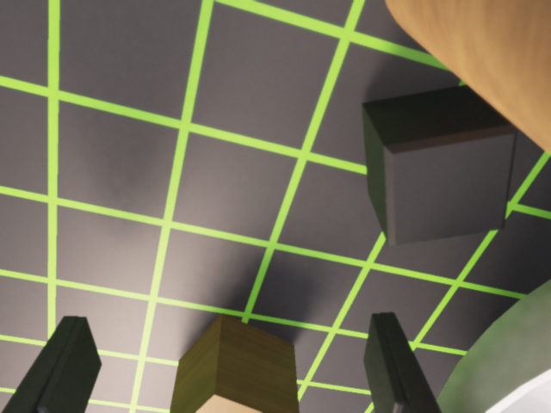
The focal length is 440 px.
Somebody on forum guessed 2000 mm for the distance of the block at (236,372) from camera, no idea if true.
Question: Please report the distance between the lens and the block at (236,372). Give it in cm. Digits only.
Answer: 14.4

